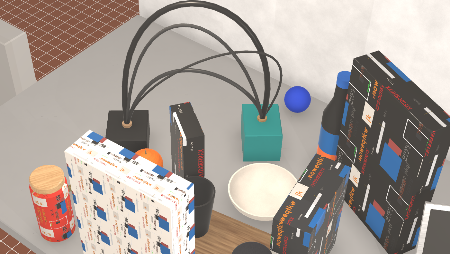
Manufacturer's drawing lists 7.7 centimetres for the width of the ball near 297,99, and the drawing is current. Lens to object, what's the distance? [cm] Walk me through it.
Real span = 7.7 cm (your figure)
Edges: (284, 99), (310, 99)
Apparent span = 310 - 284 = 26 px
Focal length ≈ 700 px
Depth = focal length · real span / apparent span = 700 · 7.7 / 26 = 207.3 cm
